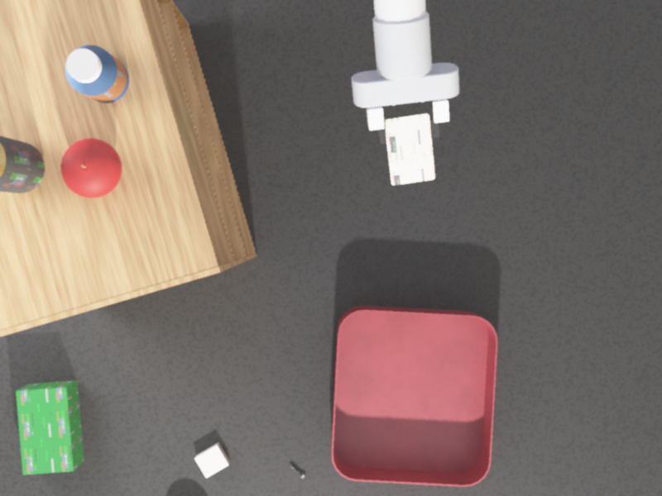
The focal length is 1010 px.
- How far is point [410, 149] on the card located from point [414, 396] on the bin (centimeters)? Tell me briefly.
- 49.8cm or so.
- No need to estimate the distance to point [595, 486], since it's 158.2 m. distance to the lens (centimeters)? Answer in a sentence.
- That 158.2 m doesn't fit this picture. I'd estimate 158.2cm.
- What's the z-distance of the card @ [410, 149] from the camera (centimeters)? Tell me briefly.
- Estimated at 122.4cm.
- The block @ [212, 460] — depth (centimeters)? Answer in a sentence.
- It's about 155.9cm away.
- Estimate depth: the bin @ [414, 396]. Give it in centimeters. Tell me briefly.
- Close to 157.5cm.
